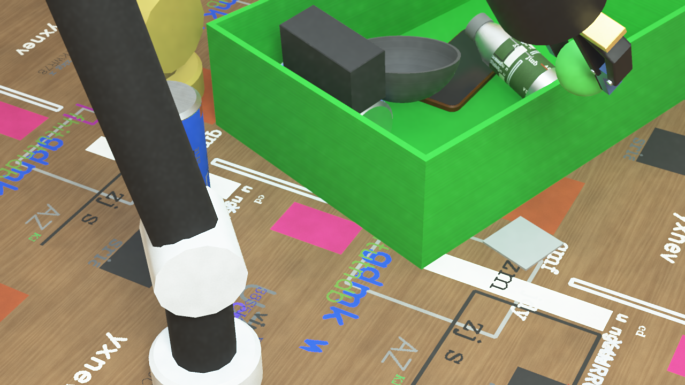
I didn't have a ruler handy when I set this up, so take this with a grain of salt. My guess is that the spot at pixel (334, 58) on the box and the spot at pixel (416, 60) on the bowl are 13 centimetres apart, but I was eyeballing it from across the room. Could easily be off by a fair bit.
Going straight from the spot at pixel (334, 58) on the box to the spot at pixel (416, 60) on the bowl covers 16.6 centimetres.
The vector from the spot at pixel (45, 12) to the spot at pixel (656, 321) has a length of 80.7 centimetres.
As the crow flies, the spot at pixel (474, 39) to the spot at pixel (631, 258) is 31.6 centimetres.
